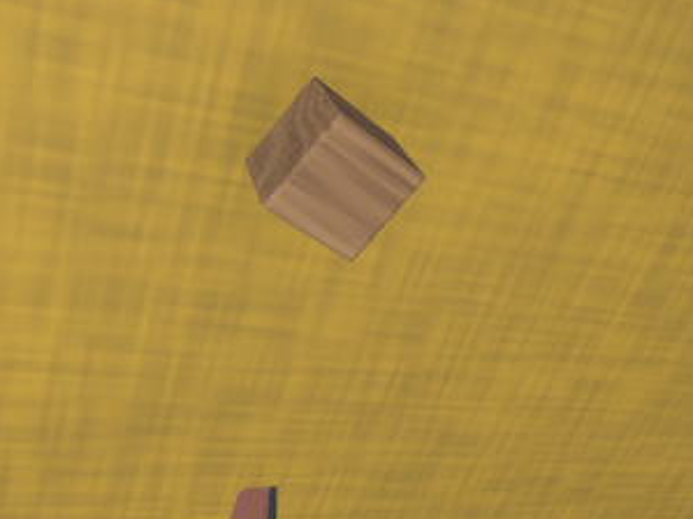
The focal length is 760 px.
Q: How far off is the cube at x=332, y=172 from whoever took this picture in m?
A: 0.216
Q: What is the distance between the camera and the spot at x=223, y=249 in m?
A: 0.261
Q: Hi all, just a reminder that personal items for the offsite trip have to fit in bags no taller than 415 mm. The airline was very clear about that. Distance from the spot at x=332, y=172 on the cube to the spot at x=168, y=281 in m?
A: 0.08
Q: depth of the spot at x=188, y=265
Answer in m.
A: 0.261
